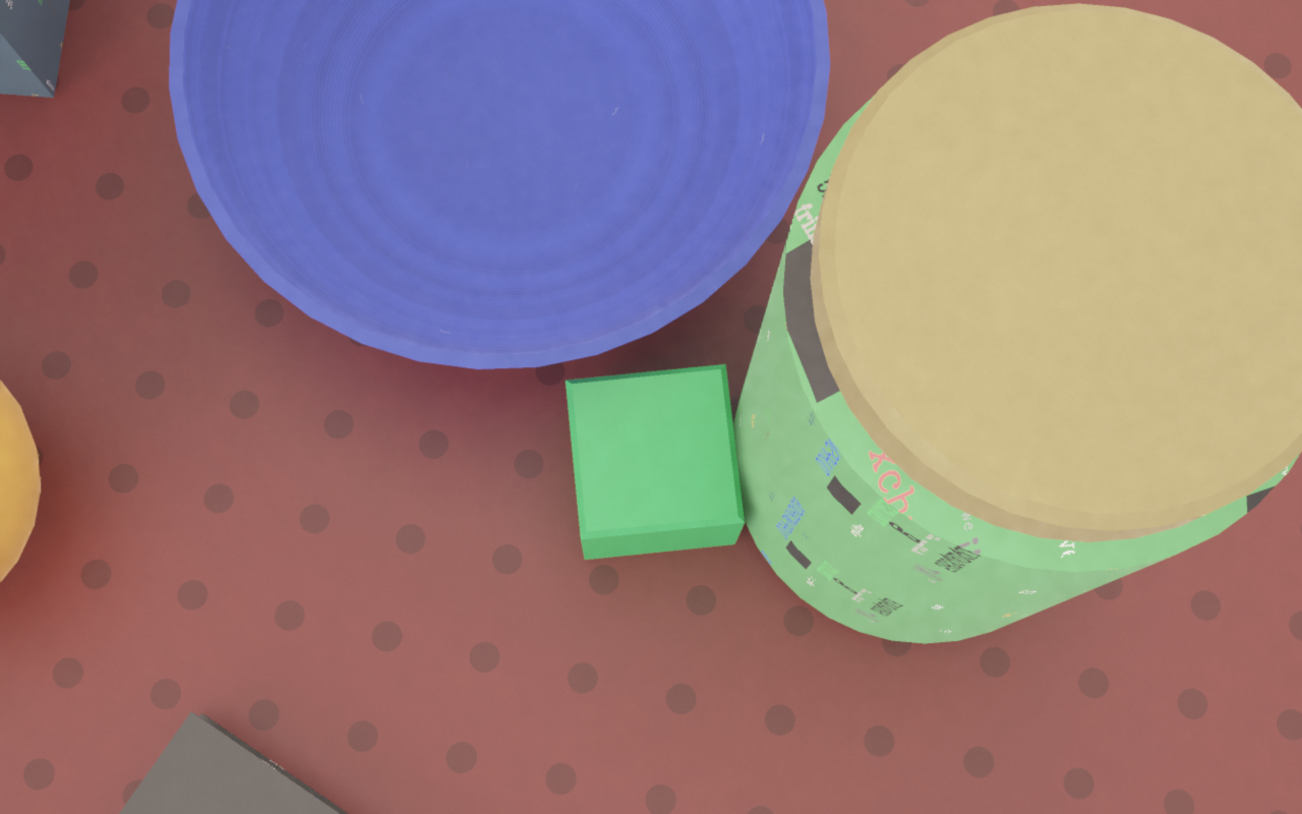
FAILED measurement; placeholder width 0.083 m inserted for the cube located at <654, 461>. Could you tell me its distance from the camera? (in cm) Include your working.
Physical size ≈ 3.4 cm
Edges: (573, 470), (735, 453)
Size in the image = sqrt((735 - 573)^2 + (470 - 453)^2) = 163 px
Focal length ≈ 1650 px
Distance = focal length * physical size / size in the image = 1650 * 3.4 / 163 = 34.4 cm
